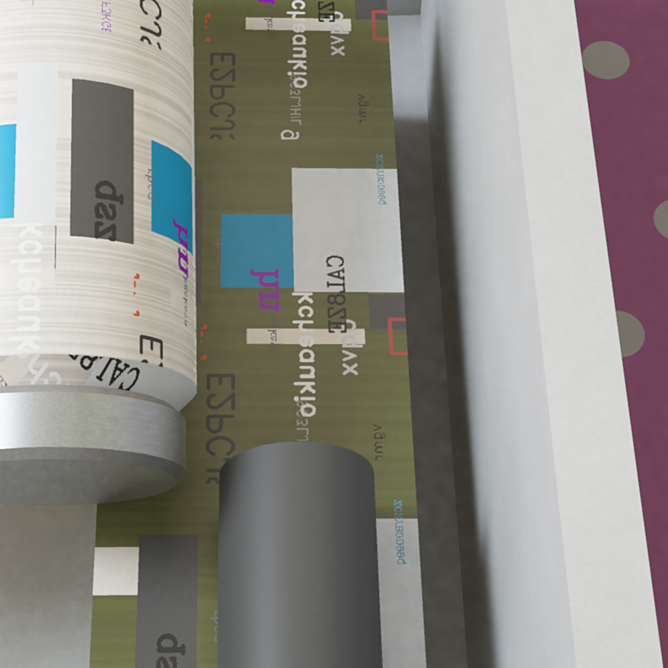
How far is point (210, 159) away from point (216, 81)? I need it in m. 0.025
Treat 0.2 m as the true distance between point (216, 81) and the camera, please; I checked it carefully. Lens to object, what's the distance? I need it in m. 0.2
